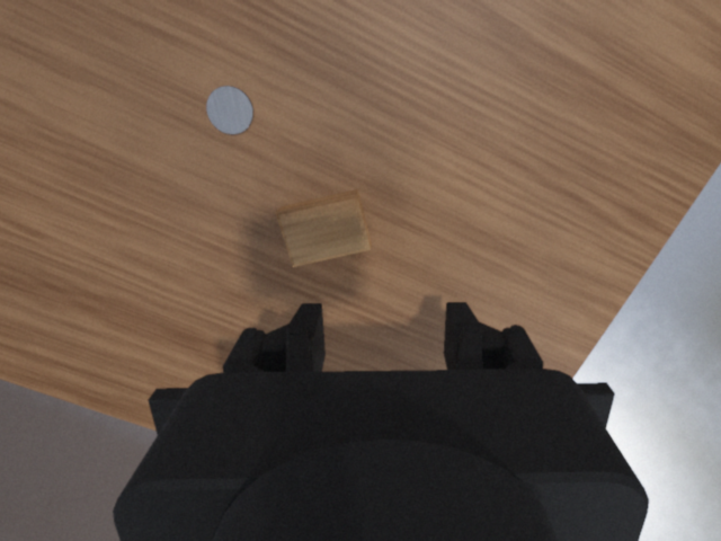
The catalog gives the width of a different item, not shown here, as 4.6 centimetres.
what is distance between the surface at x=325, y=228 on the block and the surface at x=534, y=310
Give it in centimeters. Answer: approximately 10.7 centimetres
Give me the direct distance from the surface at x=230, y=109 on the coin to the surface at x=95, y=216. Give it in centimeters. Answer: approximately 7.7 centimetres
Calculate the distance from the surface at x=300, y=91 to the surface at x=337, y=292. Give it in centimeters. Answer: approximately 8.8 centimetres
